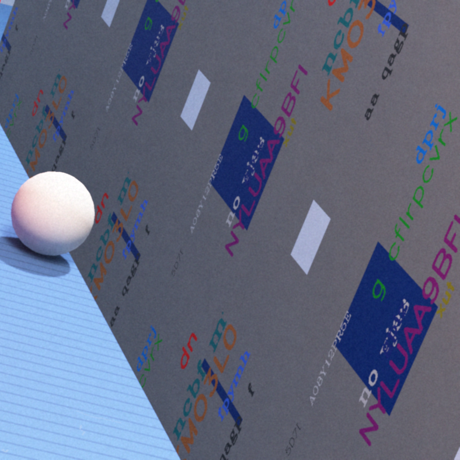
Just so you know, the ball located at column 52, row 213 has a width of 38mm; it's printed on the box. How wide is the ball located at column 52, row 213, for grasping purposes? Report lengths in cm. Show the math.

True size = 3.8 cm (from the question)
Answer: 3.8 cm
